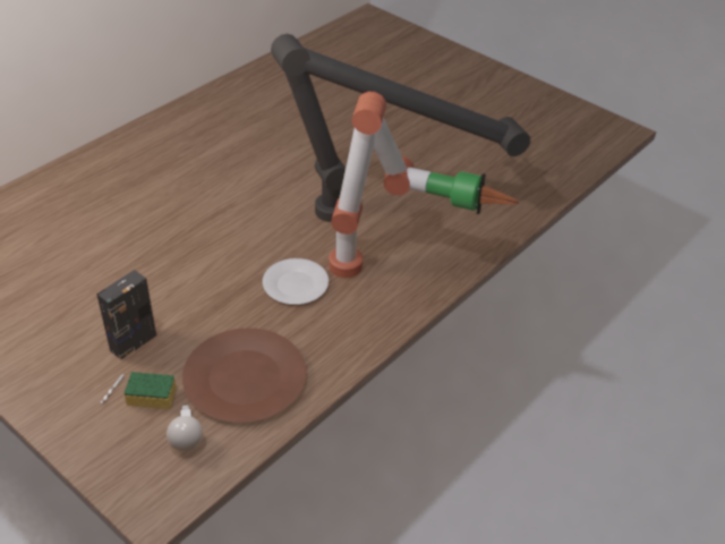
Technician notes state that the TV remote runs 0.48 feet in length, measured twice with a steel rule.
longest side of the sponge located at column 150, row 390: 0.3 feet.
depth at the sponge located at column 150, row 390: 5.9 feet.
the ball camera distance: 5.5 feet.
